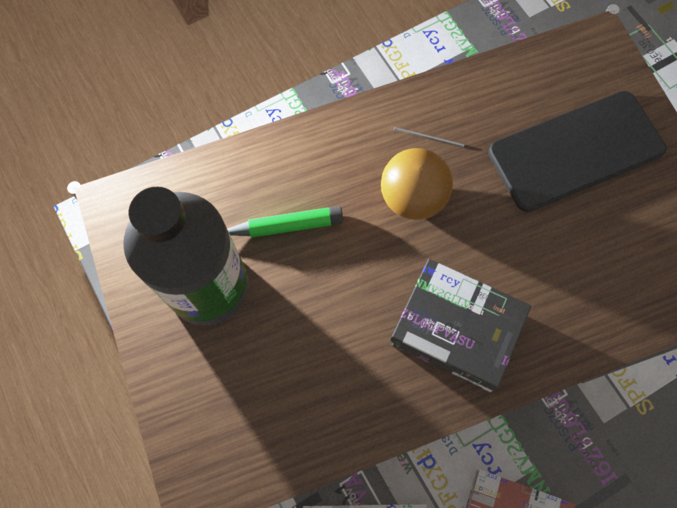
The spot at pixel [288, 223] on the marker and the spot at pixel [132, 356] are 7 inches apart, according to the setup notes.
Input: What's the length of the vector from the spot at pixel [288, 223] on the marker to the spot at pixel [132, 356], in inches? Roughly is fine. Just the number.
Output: 7
